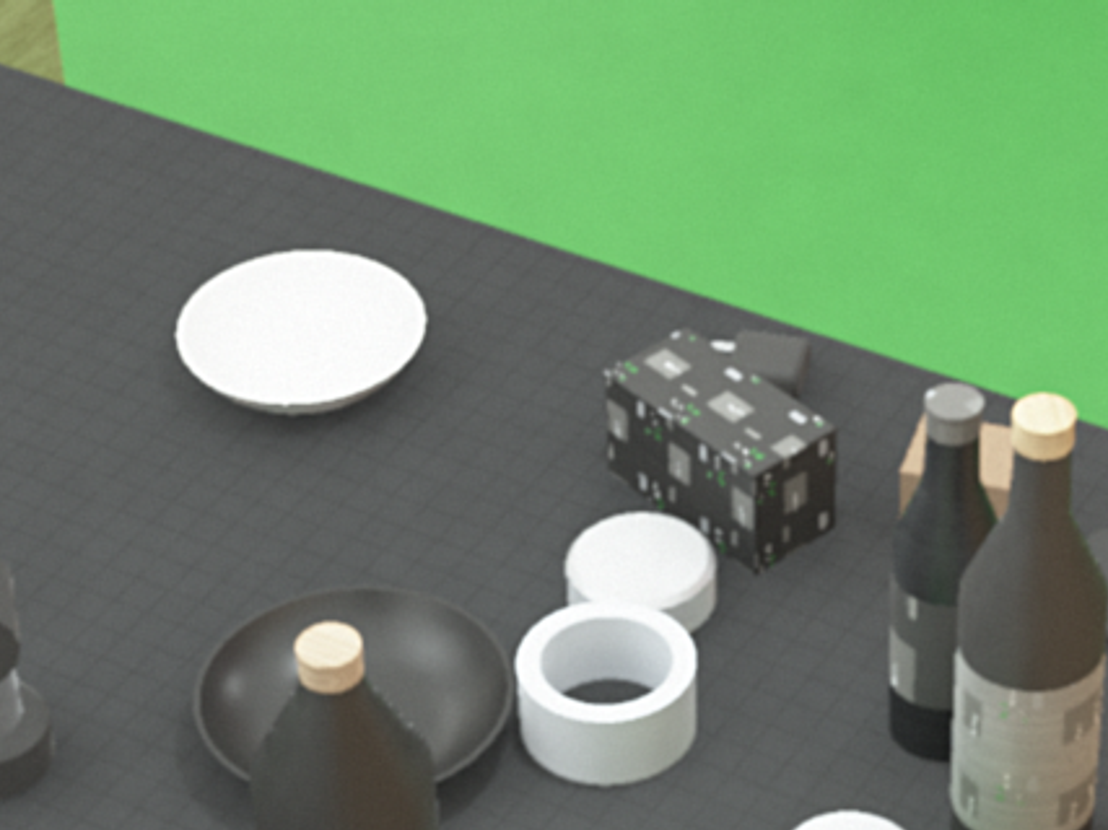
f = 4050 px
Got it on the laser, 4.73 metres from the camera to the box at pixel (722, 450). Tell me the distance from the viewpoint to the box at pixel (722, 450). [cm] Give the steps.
Depth ≈ 473.0 cm (from the question)
Answer: 473.0 cm
